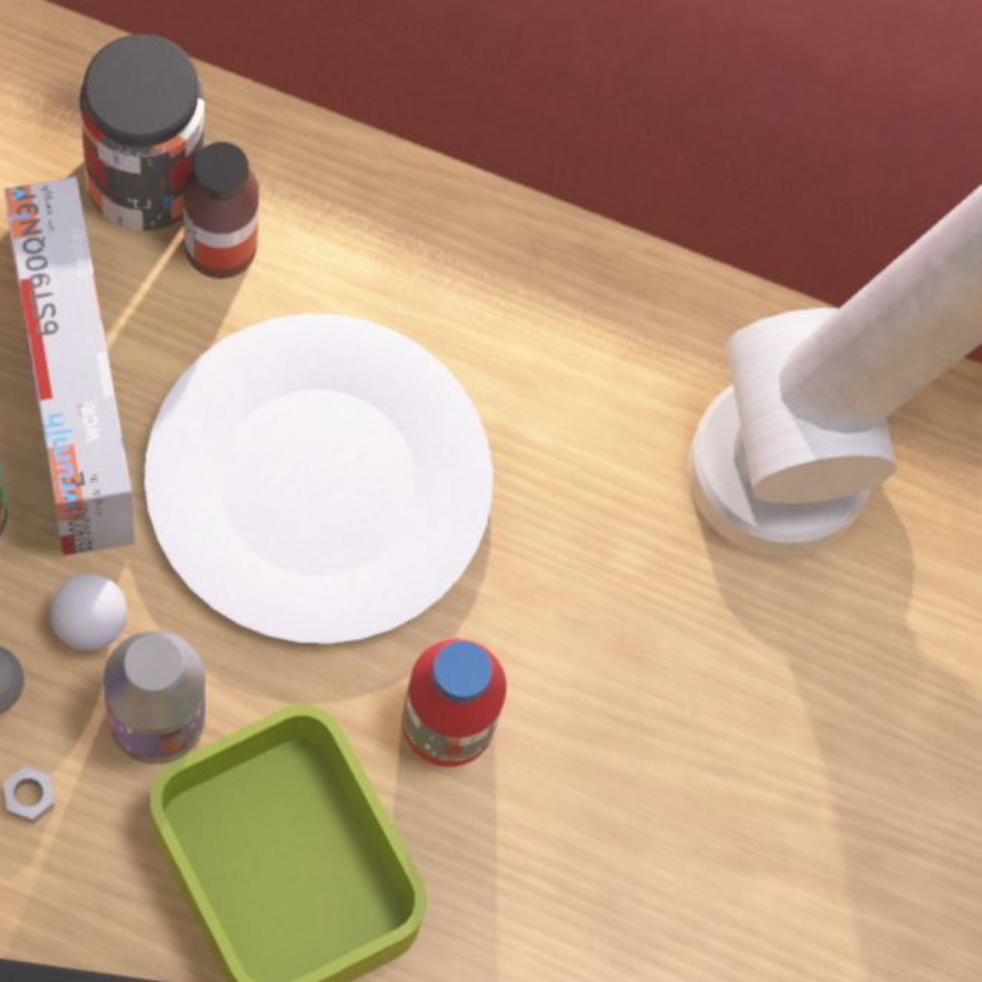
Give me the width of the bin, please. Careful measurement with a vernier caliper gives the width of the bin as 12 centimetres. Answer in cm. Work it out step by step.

Physical size ~ 12.0 cm (your figure)
So the width is 12.0 cm.
